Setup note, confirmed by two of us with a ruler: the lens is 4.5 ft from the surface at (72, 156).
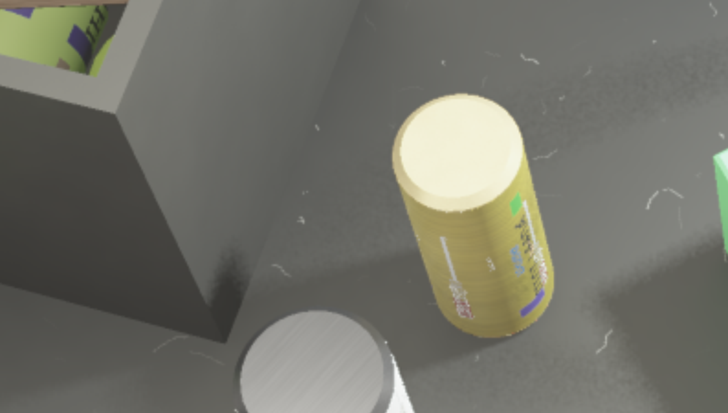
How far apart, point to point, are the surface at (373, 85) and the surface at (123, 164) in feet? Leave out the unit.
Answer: 0.8
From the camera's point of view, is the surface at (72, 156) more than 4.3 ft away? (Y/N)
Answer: Y
